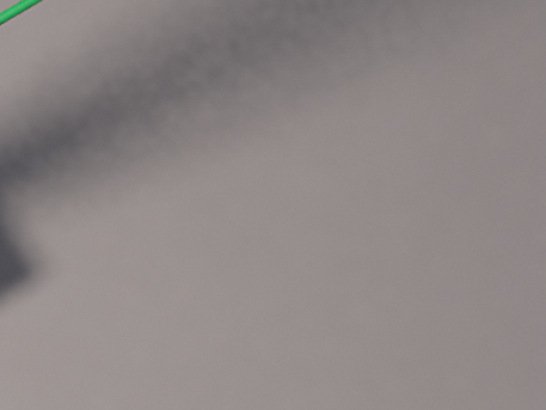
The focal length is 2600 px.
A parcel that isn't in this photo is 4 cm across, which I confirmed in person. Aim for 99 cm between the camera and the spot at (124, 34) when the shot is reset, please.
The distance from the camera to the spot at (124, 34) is 117 cm.
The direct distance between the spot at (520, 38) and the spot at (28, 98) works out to 22 cm.
